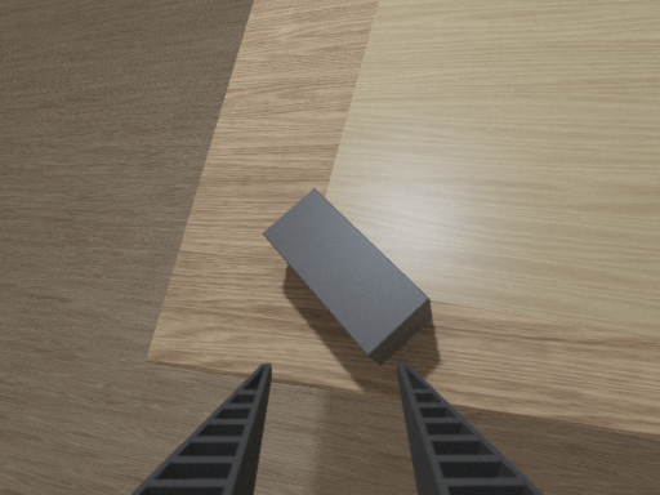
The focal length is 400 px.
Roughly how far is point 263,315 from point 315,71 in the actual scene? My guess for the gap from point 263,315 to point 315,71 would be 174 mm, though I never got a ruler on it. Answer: 204 mm.
